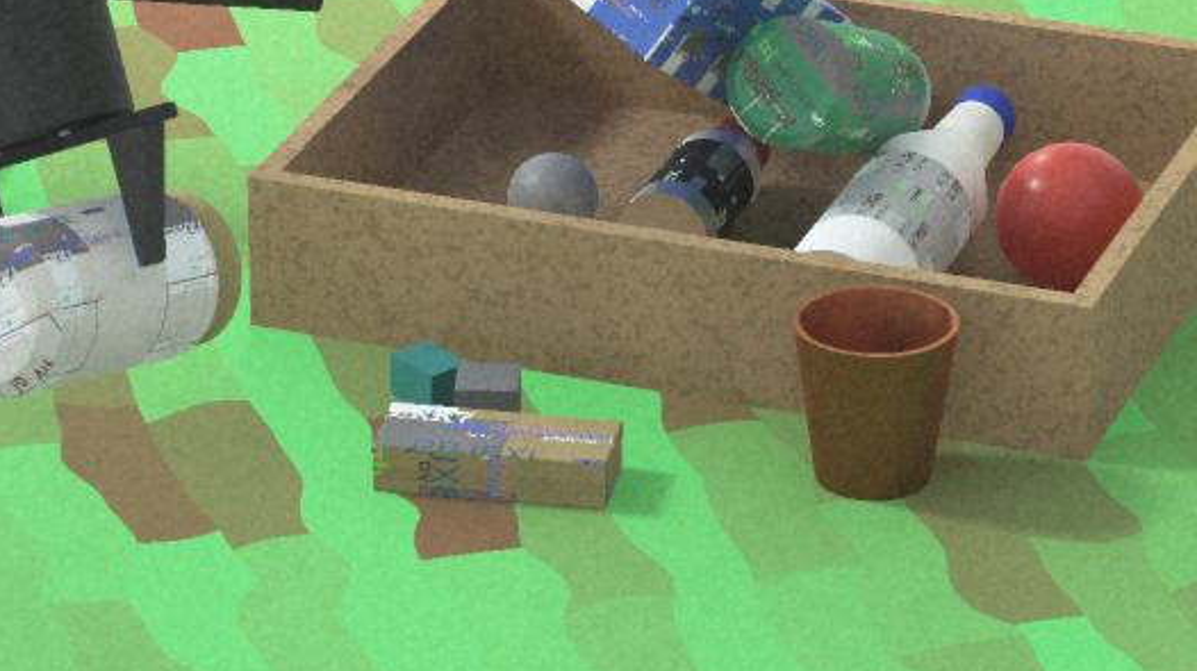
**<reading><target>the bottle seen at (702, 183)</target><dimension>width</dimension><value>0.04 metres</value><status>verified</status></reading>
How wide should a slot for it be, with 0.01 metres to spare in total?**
That would be 0.05 metres.

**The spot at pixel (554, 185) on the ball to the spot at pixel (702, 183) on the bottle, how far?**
The spot at pixel (554, 185) on the ball and the spot at pixel (702, 183) on the bottle are 0.07 metres apart.

